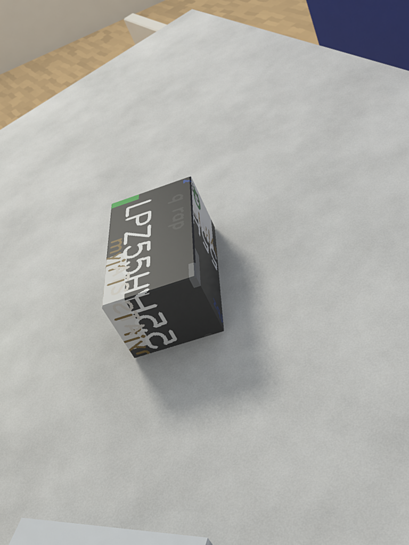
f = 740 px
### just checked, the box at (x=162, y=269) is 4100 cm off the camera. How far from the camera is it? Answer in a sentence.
That 4100 cm doesn't fit this picture. I'd estimate 36 cm.

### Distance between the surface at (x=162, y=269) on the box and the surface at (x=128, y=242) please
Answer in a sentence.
The distance is about 4 cm.

